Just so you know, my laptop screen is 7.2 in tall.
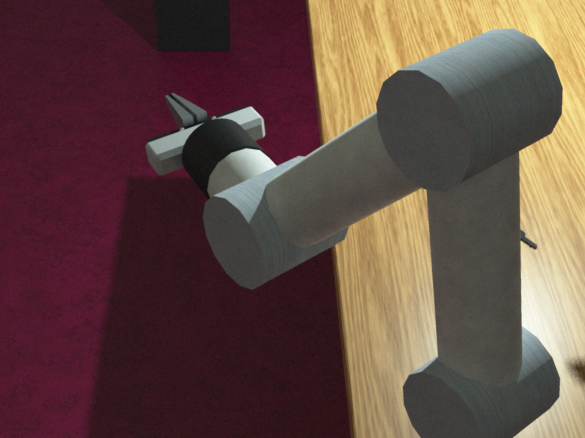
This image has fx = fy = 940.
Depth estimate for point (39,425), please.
about 72.2 in
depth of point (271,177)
about 30.7 in
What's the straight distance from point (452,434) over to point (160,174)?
about 14.2 in
